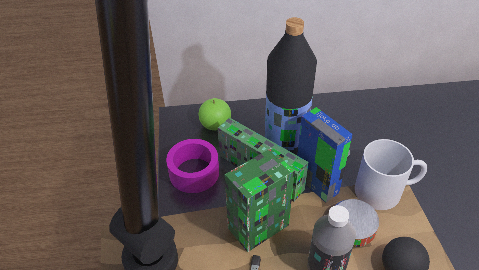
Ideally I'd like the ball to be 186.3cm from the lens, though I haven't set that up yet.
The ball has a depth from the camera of 75.3cm.
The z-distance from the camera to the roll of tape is 97.8cm.
